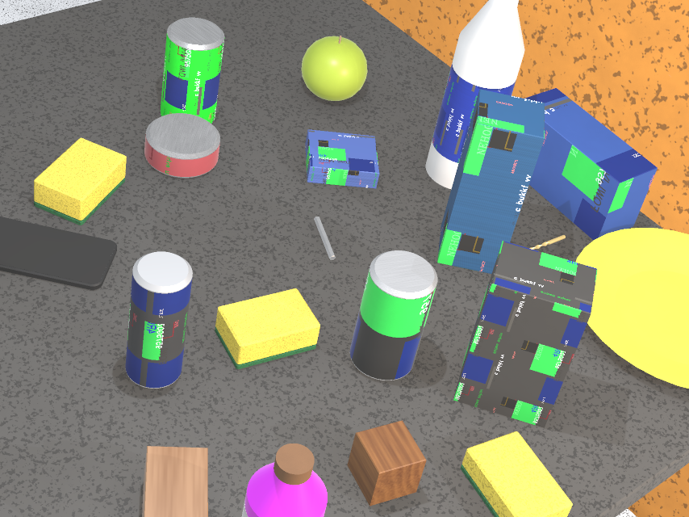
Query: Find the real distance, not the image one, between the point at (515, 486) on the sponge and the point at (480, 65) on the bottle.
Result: 485mm.
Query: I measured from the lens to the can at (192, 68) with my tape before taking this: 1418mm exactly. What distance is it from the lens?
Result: 1418mm.
